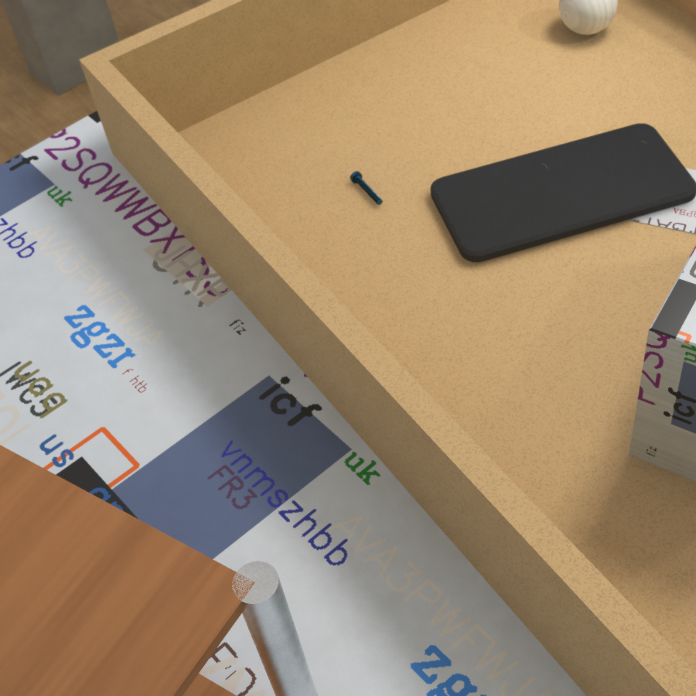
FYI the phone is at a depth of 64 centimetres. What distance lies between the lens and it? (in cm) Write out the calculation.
Depth = 64.0 cm, as given
No estimate is needed, so the answer is 64.0 cm.
